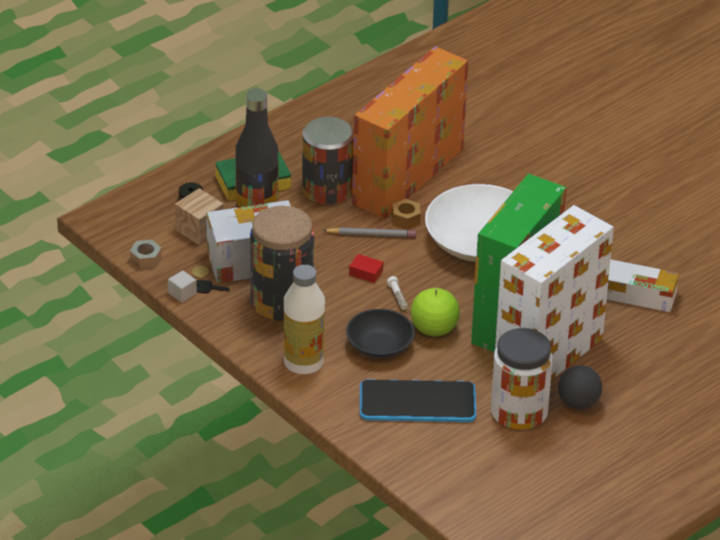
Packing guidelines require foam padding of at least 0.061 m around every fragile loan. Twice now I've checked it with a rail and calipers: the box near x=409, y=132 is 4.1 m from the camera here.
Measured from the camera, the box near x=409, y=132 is 4.1 m away.
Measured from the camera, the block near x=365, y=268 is 4.04 m away.
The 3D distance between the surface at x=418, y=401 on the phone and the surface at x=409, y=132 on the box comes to 0.44 m.
